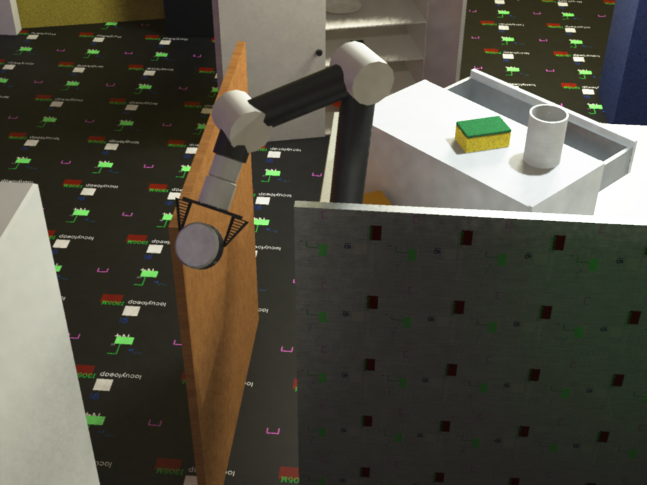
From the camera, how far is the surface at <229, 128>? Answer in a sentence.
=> The z-distance from the camera to the surface at <229, 128> is 1.7m.
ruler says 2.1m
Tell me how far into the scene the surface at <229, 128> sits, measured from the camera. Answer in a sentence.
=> The surface at <229, 128> is at a depth of 2.1m.
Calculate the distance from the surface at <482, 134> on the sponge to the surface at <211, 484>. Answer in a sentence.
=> The 3D distance between the surface at <482, 134> on the sponge and the surface at <211, 484> comes to 1.32m.
